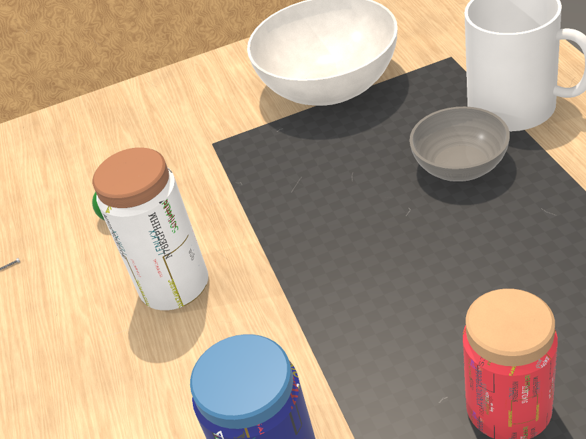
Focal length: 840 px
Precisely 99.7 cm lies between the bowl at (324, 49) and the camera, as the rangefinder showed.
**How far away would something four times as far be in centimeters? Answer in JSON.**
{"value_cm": 398.8}

